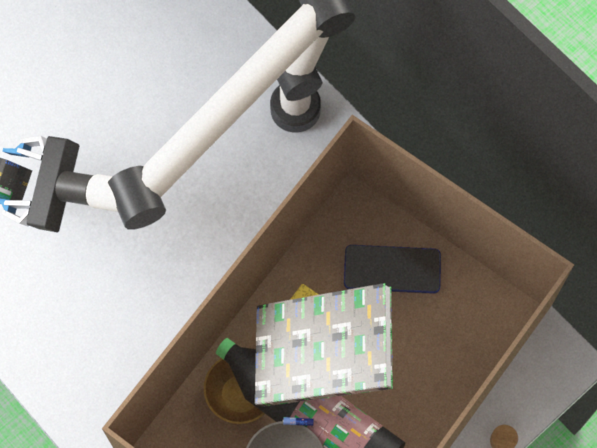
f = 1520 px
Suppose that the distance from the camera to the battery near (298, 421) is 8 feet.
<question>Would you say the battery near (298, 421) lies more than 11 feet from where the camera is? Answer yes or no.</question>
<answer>No</answer>
